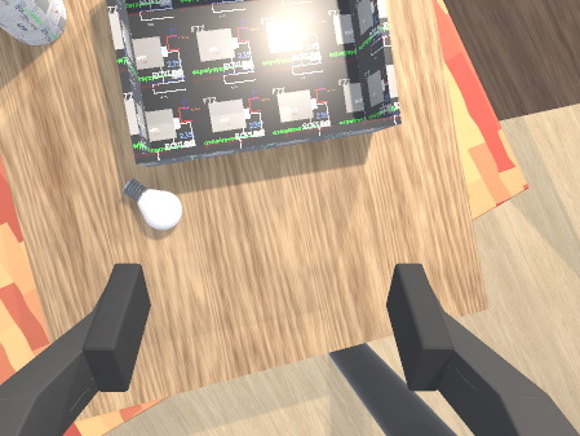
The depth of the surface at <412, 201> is 18.1 in.
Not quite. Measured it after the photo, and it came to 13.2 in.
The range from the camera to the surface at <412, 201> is 13.2 in.
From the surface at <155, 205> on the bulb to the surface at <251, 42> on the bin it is 5 in.
